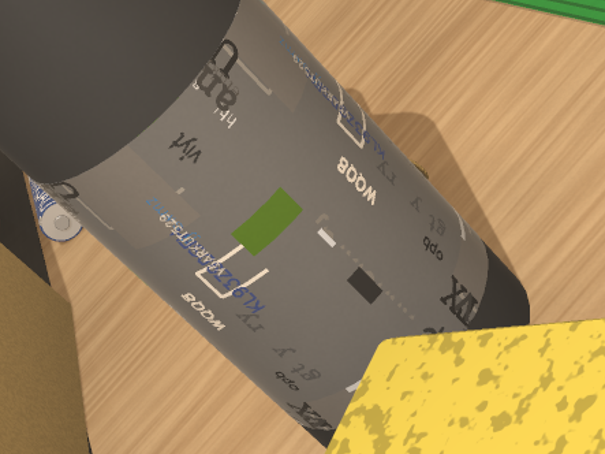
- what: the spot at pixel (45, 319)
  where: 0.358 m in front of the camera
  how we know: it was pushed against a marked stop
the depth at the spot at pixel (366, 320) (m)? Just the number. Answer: 0.237
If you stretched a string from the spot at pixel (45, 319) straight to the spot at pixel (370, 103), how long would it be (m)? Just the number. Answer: 0.087
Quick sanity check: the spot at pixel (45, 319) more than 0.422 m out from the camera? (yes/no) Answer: No.
